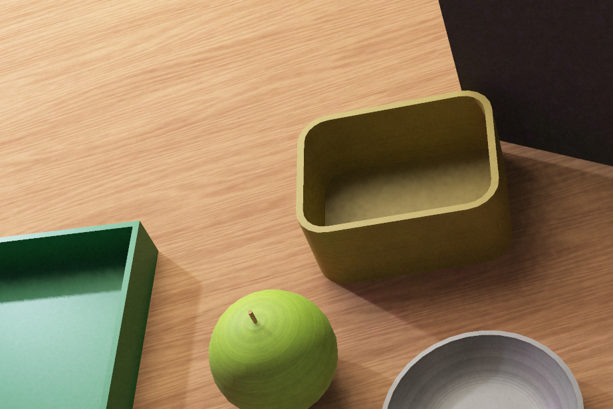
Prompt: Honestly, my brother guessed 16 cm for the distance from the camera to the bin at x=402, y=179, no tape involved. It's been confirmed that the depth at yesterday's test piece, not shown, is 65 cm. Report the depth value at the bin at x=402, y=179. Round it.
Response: Roughly 85 cm

